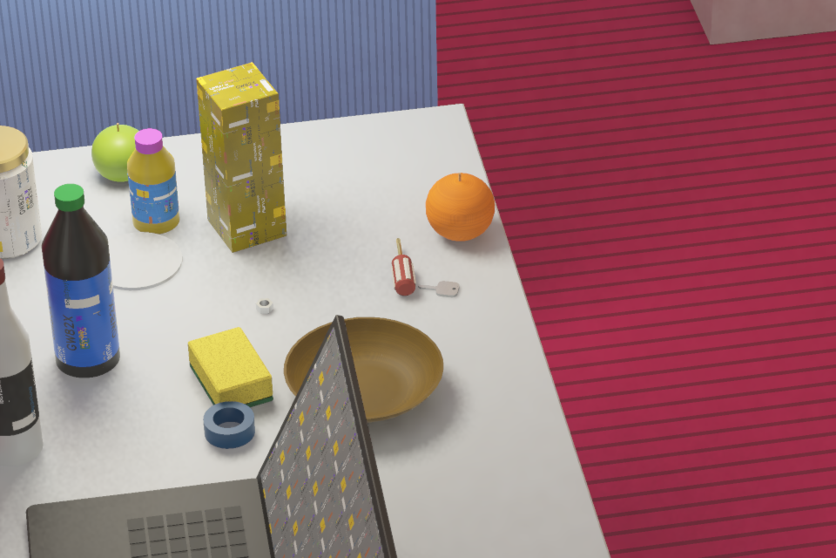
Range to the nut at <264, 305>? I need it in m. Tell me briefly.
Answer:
3.12 m from the camera.
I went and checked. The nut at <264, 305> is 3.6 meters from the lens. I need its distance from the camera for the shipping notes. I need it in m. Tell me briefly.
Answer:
According to the information above, 3.6 m.
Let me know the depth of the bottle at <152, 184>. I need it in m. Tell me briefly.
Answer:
3.67 m.
